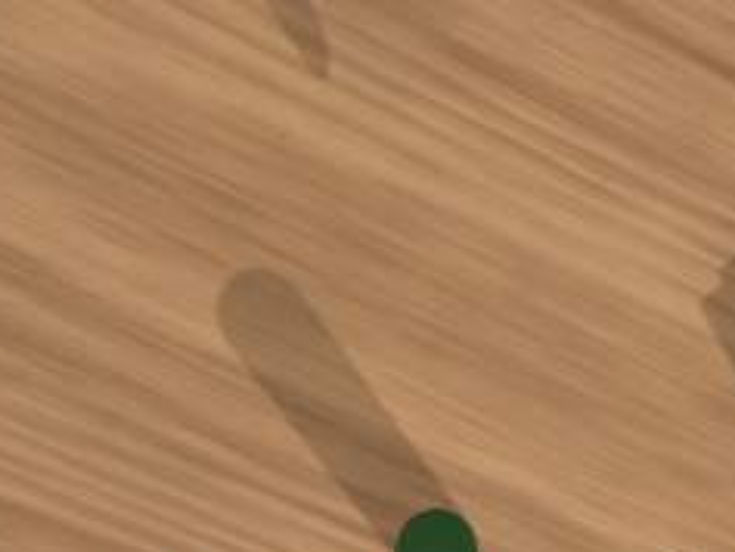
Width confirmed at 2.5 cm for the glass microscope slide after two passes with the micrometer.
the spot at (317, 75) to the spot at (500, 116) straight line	5.7 cm
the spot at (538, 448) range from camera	17.5 cm
